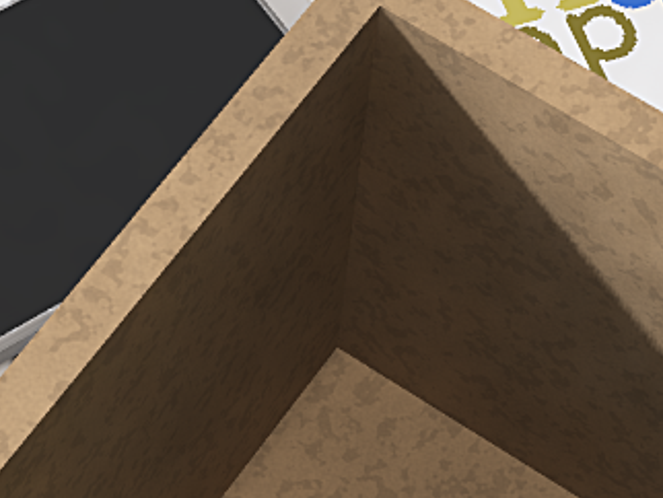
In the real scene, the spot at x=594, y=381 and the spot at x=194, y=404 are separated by 0.072m, point to point.
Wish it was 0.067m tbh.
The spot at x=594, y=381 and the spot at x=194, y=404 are 0.072m apart.
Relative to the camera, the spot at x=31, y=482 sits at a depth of 0.404m.
